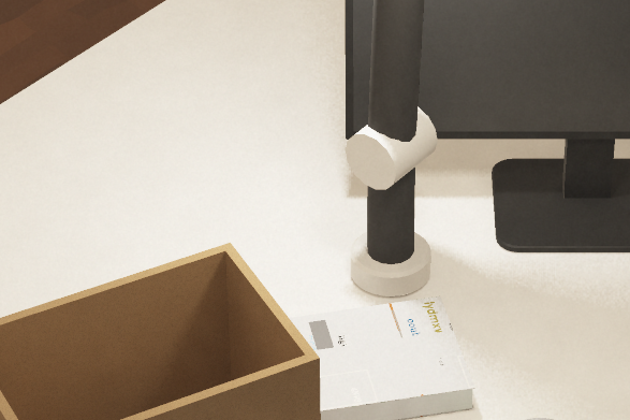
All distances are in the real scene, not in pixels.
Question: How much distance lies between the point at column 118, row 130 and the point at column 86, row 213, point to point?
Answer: Close to 0.5 ft.

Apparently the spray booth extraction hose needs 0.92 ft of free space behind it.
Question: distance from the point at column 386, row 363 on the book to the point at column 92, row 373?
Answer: About 1.1 ft.

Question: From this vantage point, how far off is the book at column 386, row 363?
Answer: About 8.7 ft.

